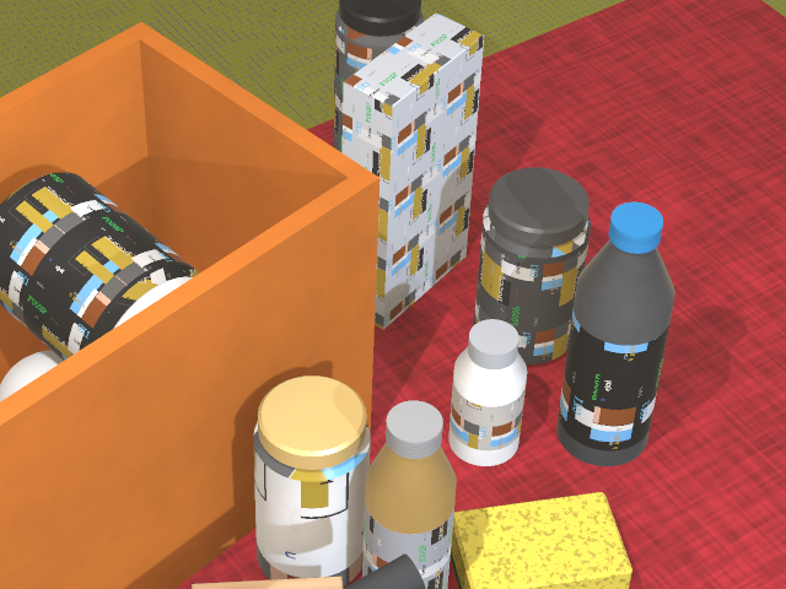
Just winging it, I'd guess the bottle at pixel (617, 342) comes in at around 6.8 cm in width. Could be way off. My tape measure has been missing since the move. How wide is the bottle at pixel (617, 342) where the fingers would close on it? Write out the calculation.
Depth ≈ 113.5 cm
Edge pixels: (571, 327), (666, 341)
Size in the image = √((666 - 571)² + (341 - 327)²) = 96 px
Focal length ≈ 1900 px
True size = depth · size in the image / focal length = 113.5 · 96 / 1900 = 5.7 cm
